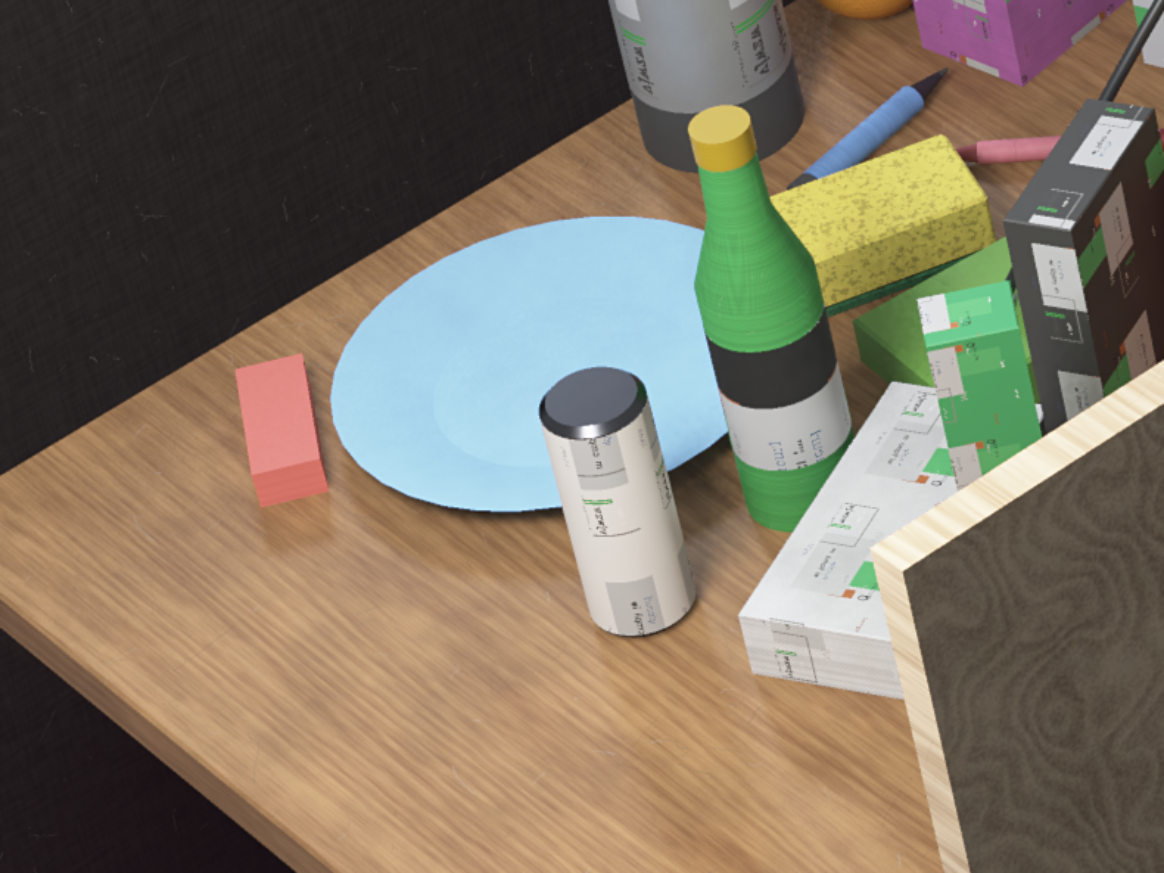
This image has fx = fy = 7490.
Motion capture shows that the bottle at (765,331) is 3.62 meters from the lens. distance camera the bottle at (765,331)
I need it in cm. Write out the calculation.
Distance from the camera = 362.0 cm (your figure)
No estimate is needed, so the answer is 362.0 cm.
